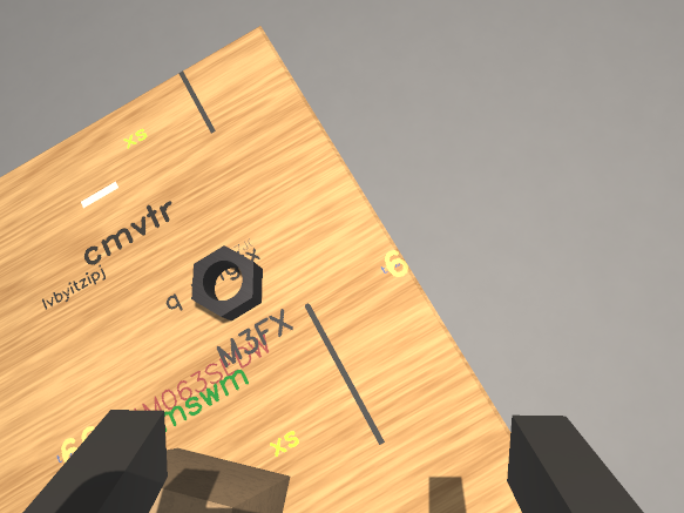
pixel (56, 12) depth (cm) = 154.5
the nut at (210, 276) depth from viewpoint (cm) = 30.2
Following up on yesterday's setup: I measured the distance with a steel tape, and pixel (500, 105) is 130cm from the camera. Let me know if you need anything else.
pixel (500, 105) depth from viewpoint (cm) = 130
